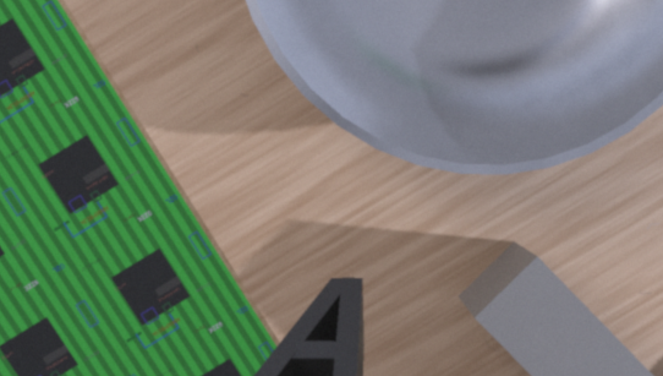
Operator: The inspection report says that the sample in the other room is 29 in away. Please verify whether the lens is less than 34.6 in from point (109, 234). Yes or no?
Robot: no
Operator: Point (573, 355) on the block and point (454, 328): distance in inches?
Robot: 1.9
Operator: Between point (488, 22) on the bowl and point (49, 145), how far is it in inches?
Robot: 33.6
